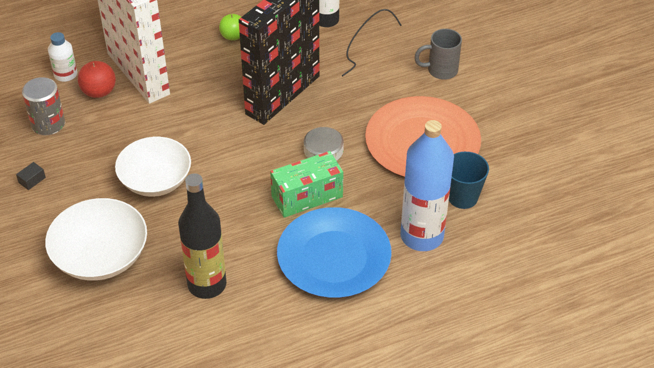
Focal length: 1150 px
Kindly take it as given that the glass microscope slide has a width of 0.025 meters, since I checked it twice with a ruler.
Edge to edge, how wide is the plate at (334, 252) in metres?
0.22 meters
